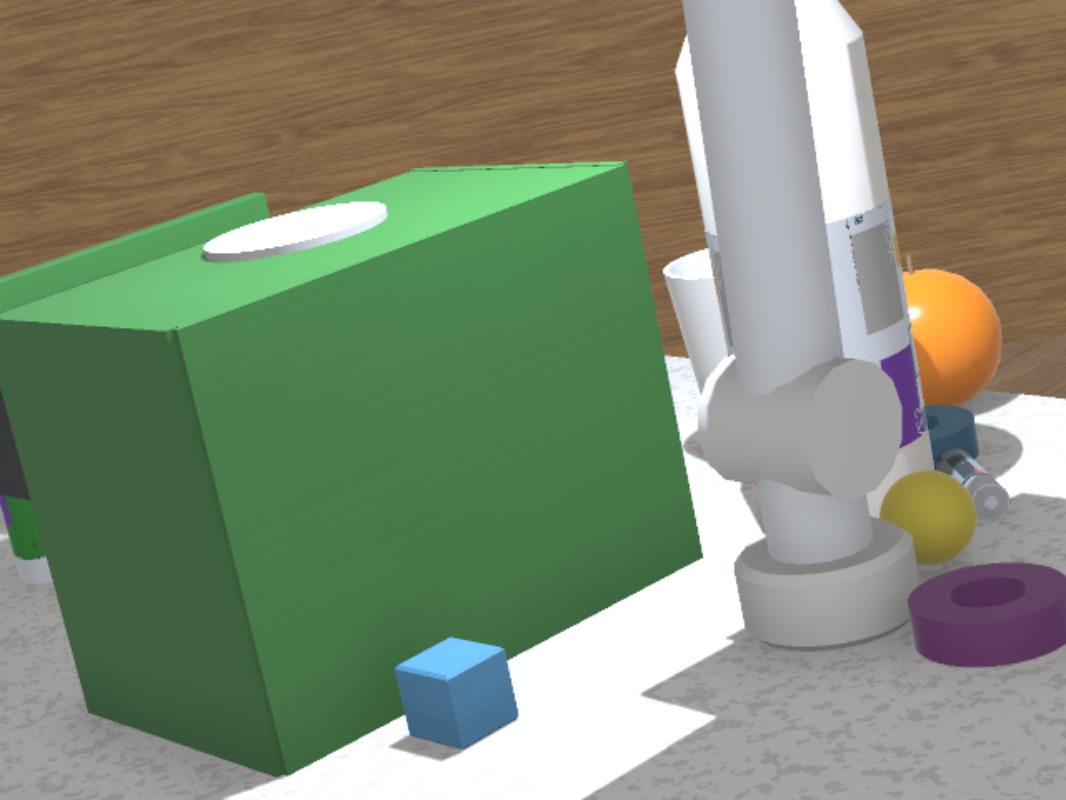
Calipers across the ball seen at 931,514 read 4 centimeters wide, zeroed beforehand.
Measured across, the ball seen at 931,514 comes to 4 centimeters.
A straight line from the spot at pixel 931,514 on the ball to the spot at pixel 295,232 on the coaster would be 30.2 centimeters long.
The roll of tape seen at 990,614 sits 85.3 centimeters from the camera.
